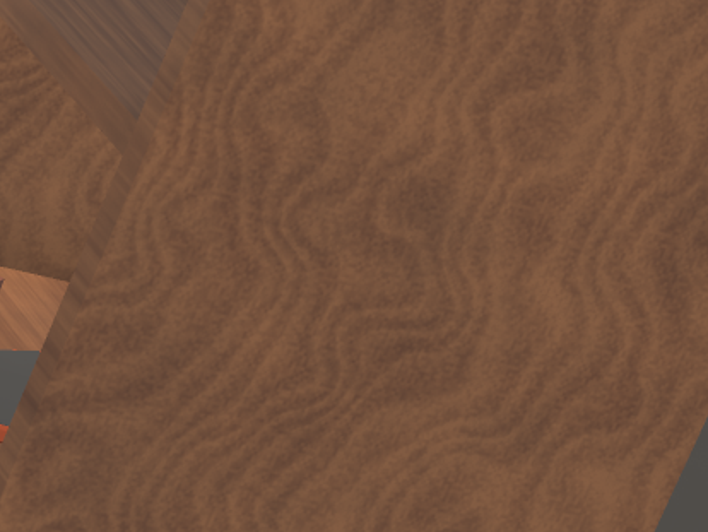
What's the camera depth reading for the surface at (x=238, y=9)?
It's roughly 2.05 meters from the lens.
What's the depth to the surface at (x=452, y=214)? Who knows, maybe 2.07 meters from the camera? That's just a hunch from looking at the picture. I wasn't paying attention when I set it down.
Around 2.13 meters.
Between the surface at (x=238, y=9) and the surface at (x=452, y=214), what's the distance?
Close to 0.14 meters.
